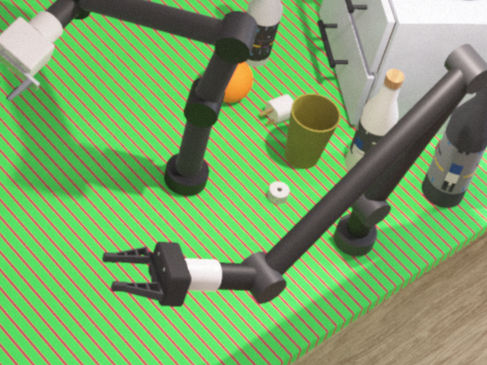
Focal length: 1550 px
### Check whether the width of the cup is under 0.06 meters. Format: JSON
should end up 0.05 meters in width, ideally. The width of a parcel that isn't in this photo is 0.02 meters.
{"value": false}

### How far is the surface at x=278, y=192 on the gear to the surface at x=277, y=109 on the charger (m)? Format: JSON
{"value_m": 0.17}

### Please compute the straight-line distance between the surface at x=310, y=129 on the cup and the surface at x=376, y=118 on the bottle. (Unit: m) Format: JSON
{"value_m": 0.11}

